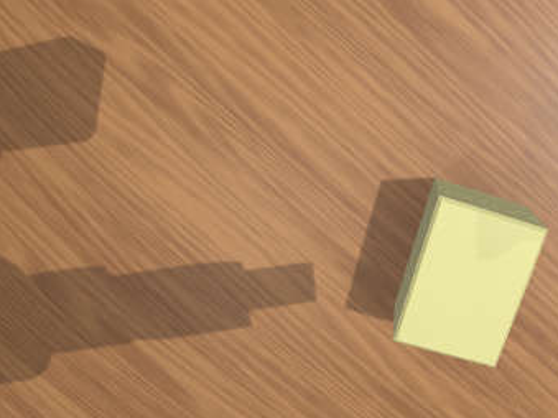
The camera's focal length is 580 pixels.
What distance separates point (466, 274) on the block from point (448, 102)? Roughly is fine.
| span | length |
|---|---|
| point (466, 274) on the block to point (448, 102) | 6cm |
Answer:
6cm.
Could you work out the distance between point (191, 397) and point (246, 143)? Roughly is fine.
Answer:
11cm.
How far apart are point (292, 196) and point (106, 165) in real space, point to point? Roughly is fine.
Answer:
7cm.
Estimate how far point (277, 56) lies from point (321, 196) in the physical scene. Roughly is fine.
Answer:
5cm.
